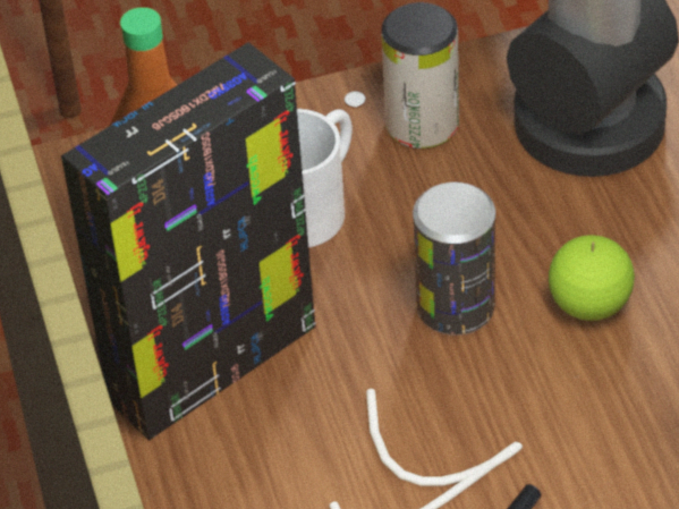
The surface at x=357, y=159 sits 2.14 m from the camera.
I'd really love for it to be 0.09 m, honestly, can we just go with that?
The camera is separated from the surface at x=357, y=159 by 2.14 m.
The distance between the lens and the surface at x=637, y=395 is 1.94 m.
